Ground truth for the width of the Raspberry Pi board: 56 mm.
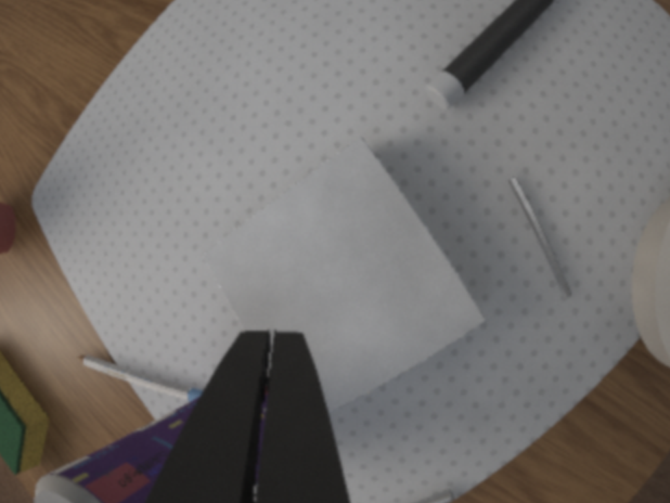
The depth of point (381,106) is 194 mm.
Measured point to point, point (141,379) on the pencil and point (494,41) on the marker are 279 mm apart.
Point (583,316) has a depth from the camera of 169 mm.
